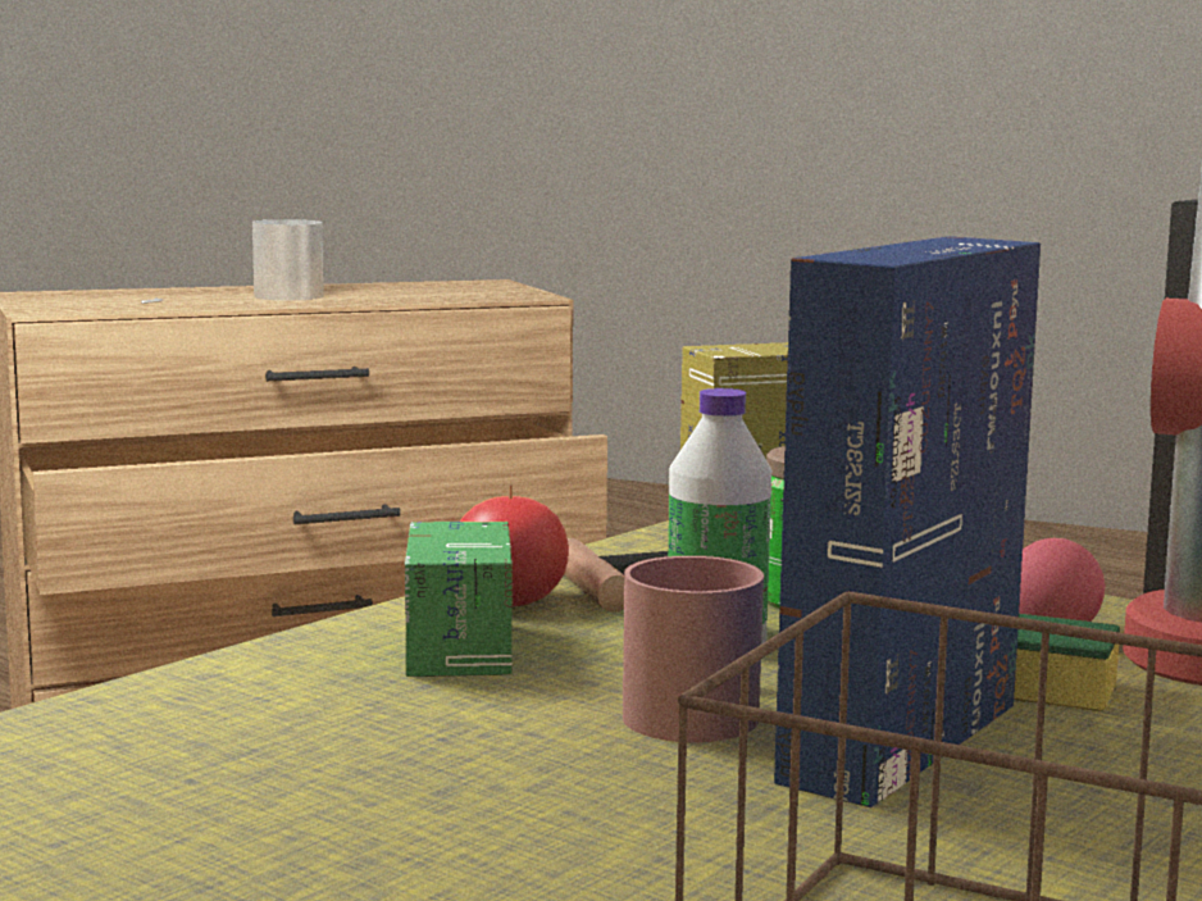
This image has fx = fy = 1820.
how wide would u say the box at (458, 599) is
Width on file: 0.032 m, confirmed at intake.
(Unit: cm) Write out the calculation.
True size = 3.2 cm (from the question)
Answer: 3.2 cm
